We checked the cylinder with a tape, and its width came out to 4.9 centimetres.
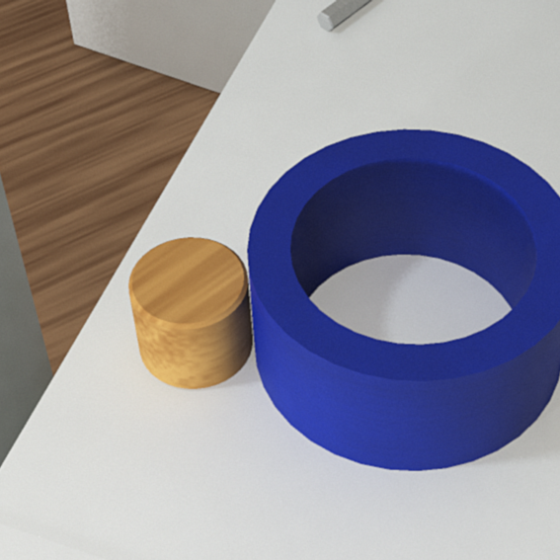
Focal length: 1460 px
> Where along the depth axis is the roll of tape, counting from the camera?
about 66.7 centimetres
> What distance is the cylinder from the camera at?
about 61.2 centimetres
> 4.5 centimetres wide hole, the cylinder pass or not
no
